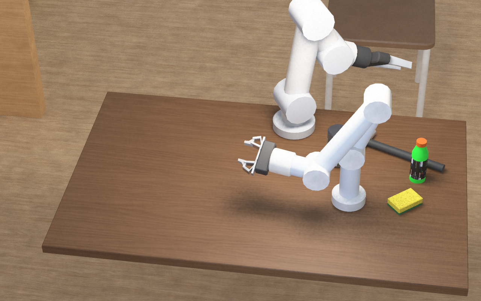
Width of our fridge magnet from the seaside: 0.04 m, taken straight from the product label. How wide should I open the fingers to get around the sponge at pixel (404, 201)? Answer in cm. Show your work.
Distance: about 305.6 cm
Edge pixels: (400, 192), (409, 210)
Size in pixels = sqrt((409 - 400)^2 + (210 - 192)^2) = 20 px
Focal length: about 1060 px
Real size = distance * size in pixels / focal length = 305.6 * 20 / 1060 = 5.8 cm
